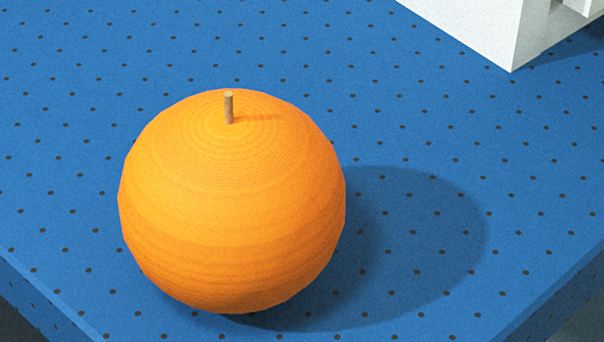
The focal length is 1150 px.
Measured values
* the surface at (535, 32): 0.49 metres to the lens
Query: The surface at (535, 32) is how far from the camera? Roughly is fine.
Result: 0.49 metres
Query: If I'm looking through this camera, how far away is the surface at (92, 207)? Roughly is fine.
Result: approximately 0.43 metres
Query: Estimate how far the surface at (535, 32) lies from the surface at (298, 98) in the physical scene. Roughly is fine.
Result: approximately 0.11 metres
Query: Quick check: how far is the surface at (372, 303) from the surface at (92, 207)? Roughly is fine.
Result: approximately 0.11 metres
